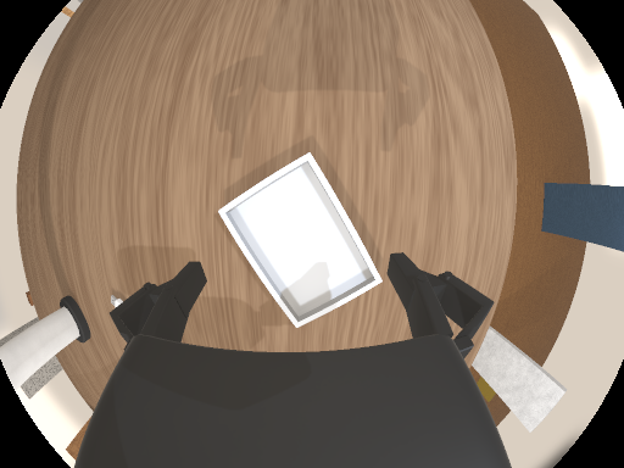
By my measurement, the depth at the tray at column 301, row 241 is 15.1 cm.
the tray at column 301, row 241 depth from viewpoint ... 15.1 cm
